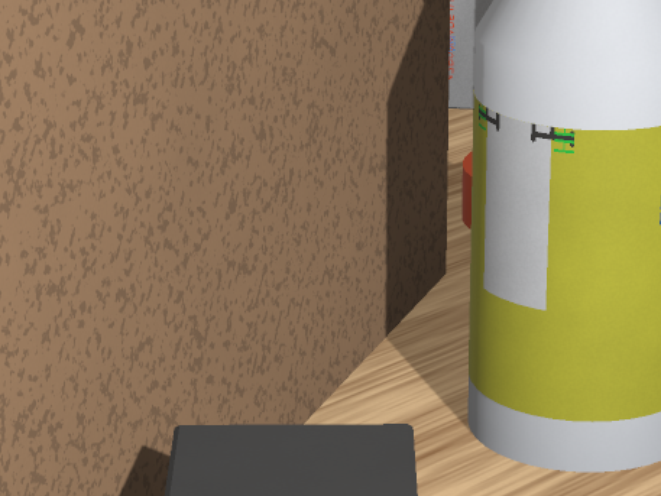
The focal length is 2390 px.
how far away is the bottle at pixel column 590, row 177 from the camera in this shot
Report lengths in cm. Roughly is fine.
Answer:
About 61 cm.
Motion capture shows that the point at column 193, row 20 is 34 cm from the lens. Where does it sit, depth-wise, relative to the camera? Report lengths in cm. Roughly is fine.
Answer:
Depth: 34 cm.
